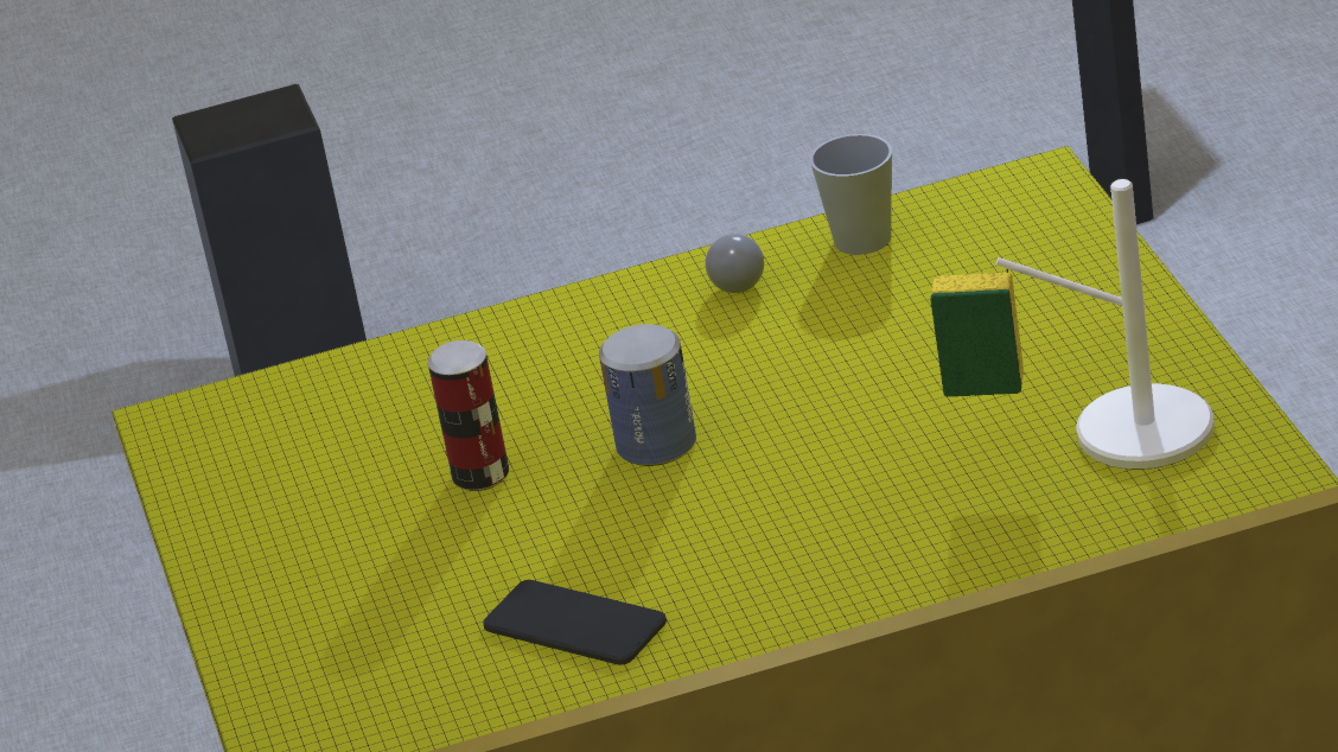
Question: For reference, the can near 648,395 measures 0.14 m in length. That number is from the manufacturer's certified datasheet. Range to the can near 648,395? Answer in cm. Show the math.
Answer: Physical size ≈ 14.0 cm (given)
Edges: (635, 325), (660, 464)
Size in the image = √((660 − 635)² + (464 − 325)²) = 141 px
Focal length ≈ 4140 px
Depth = focal length × physical size / size in the image = 4140 × 14.0 / 141 = 411.1 cm
